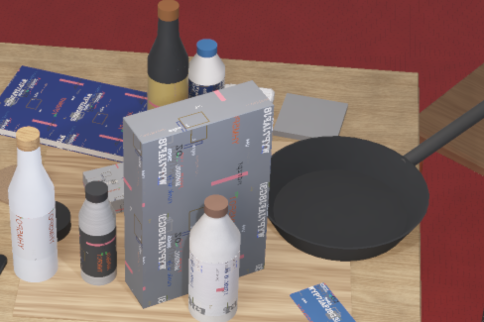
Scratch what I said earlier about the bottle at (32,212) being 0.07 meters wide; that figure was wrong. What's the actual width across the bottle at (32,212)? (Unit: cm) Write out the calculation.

Distance from the camera ≈ 205.3 cm
Endpoints: (9, 206), (54, 203)
Size in the image = sqrt((54 - 9)^2 + (206 - 203)^2) = 45 px
Focal length ≈ 1590 px
Actual size = distance from the camera * size in the image / focal length = 205.3 * 45 / 1590 = 5.8 cm
